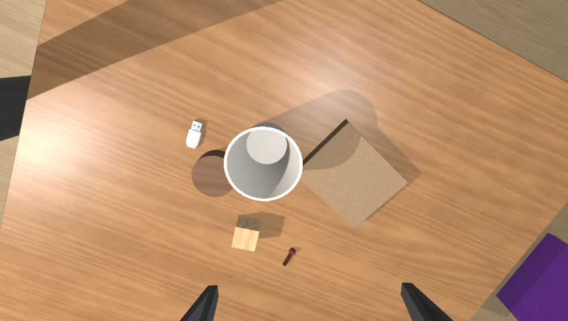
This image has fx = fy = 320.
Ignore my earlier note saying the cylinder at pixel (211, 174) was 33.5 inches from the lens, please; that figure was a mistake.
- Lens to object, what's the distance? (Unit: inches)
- 15.9 inches
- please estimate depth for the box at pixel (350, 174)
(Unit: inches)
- 16.1 inches
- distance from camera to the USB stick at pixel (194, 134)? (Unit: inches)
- 15.9 inches
